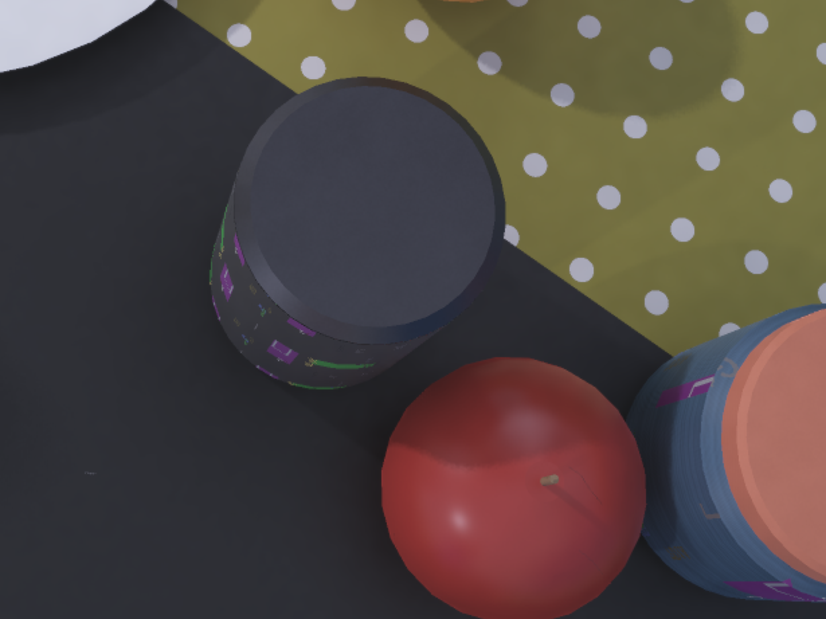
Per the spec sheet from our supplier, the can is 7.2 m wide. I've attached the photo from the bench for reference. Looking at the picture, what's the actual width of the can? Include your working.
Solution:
7.2 m can't be right, so I'll go by the picture.
Depth: about 41.5 cm
Opposite edges: (266, 120), (429, 337)
Size in the image = sqrt((429 - 266)^2 + (337 - 120)^2) = 271 px
Focal length: about 1560 px
Actual size = depth * size in the image / focal length = 41.5 * 271 / 1560 = 7.2 cm
